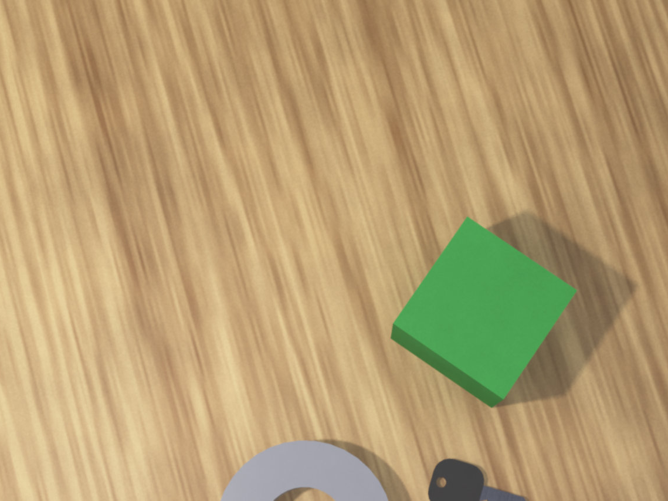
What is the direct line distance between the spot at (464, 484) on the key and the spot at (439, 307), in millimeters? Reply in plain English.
Straight-line distance, the spot at (464, 484) on the key to the spot at (439, 307): 77 millimeters.
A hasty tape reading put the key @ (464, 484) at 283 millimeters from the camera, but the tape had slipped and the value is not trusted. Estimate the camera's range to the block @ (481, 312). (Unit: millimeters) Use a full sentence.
The z-distance from the camera to the block @ (481, 312) is 501 millimeters.
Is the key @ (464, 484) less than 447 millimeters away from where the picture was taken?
Nope.
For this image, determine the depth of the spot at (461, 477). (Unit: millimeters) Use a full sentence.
In camera coordinates, the spot at (461, 477) has a depth of 534 millimeters.
